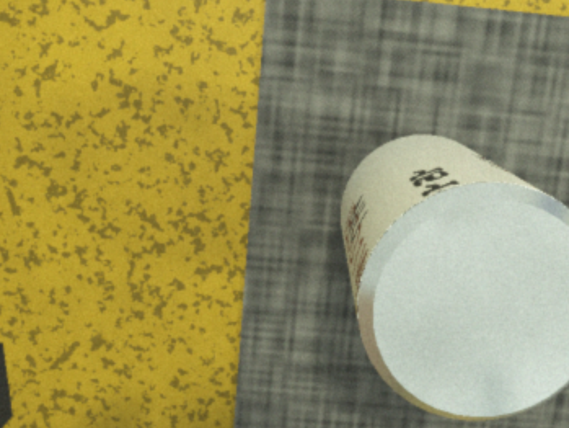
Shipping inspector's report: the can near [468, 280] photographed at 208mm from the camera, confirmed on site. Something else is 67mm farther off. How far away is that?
Going by the figure you gave, it's 275mm.
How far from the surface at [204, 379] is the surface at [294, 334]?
The straight-line distance between the surface at [294, 334] and the surface at [204, 379] is 66mm.
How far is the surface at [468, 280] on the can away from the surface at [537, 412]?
Going straight from the surface at [468, 280] on the can to the surface at [537, 412] covers 224mm.
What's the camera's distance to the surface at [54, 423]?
The surface at [54, 423] is at a depth of 399mm.
